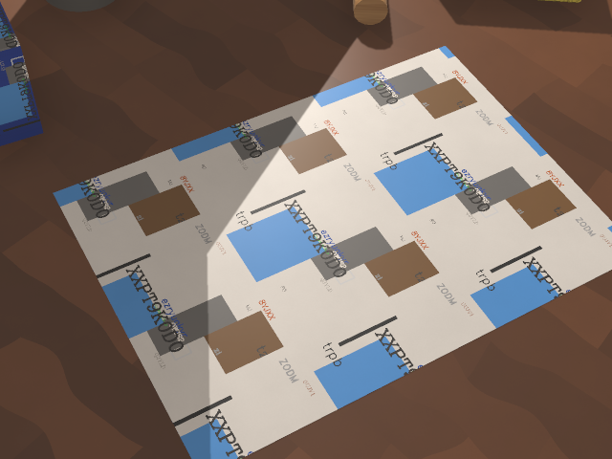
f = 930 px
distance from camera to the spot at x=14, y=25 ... 0.664 meters
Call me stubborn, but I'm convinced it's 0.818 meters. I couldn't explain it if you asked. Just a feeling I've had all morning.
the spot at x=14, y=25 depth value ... 0.664 meters
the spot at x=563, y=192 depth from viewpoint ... 0.591 meters
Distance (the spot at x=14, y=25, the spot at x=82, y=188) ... 0.166 meters
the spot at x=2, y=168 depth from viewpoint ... 0.583 meters
